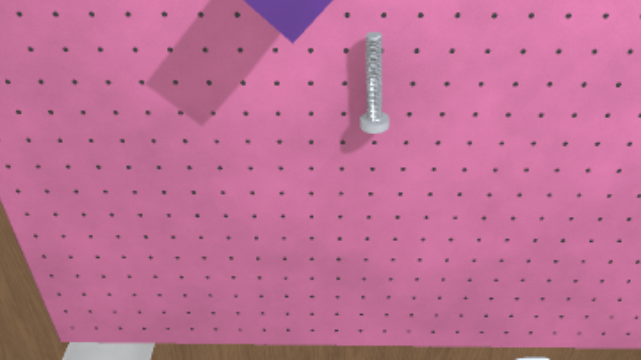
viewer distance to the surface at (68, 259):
15.1 inches.
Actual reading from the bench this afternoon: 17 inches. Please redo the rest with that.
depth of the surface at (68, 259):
17 inches.
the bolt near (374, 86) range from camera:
13.3 inches.
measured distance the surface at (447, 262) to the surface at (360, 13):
7.7 inches.
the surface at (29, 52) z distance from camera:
13.4 inches.
